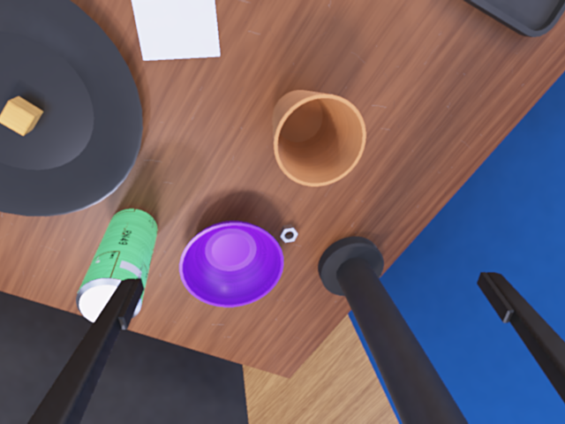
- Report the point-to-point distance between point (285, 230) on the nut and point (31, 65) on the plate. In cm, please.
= 30.9
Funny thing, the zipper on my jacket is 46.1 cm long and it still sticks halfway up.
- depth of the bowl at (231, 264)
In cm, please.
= 47.5
